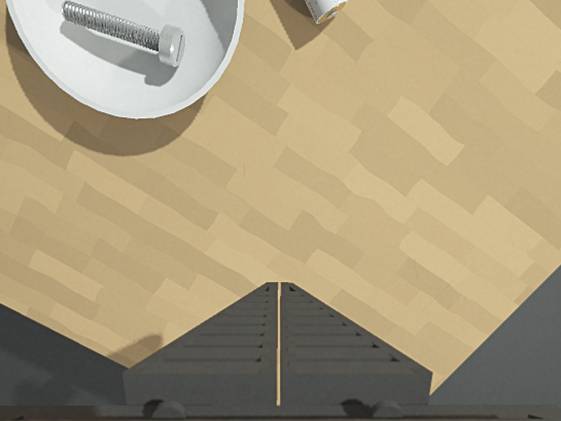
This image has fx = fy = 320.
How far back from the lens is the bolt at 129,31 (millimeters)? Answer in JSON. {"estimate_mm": 167}
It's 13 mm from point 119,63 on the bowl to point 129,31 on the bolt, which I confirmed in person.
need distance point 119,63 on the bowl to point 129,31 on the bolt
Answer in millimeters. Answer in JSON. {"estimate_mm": 13}
